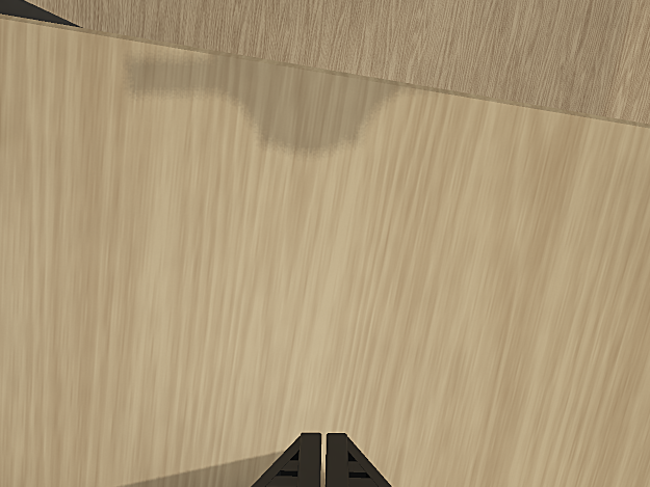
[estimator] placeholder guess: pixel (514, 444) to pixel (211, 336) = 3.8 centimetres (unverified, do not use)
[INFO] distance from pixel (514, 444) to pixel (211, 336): 16.3 centimetres.
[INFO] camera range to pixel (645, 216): 24.5 centimetres.
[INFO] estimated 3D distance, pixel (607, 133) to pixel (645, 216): 4.4 centimetres.
